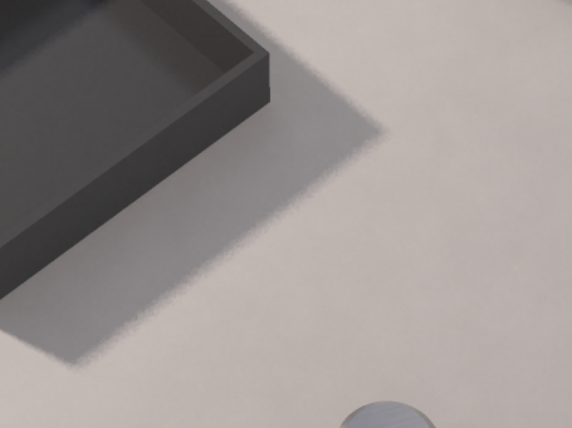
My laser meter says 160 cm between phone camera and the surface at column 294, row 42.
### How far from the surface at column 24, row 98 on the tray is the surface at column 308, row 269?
21 cm.

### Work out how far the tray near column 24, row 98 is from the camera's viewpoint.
157 cm.

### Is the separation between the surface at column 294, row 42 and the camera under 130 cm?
No.

